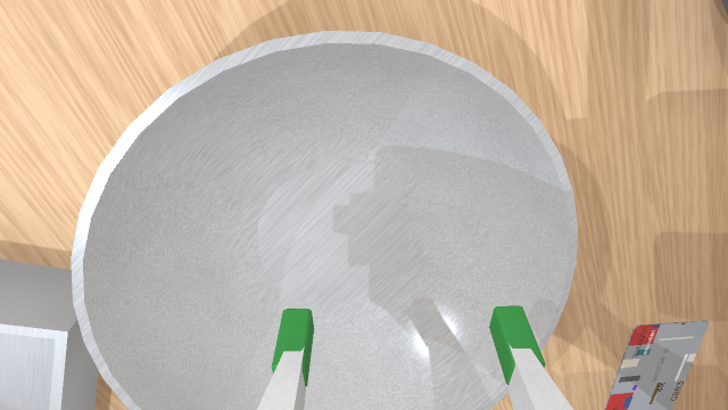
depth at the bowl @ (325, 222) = 17.7 cm
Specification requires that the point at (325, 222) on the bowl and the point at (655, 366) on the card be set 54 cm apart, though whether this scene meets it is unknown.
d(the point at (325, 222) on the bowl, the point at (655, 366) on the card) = 23.4 cm
